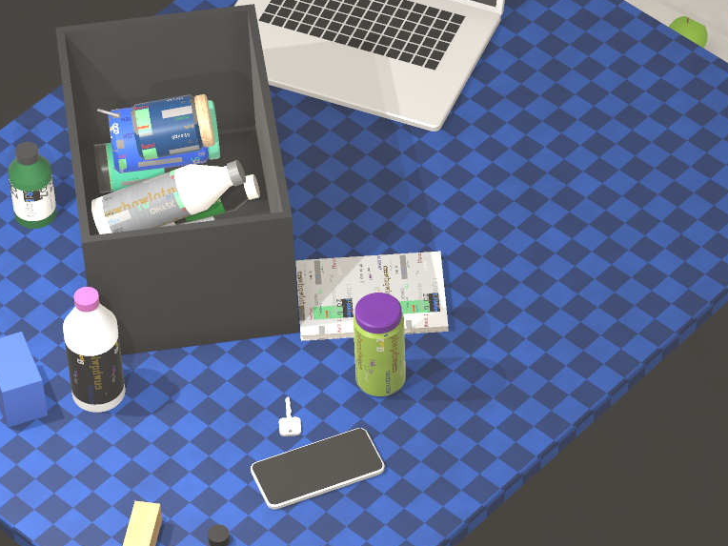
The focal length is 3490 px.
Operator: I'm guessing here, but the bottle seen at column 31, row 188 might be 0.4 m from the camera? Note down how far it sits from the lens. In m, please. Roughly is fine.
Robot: 4.5 m
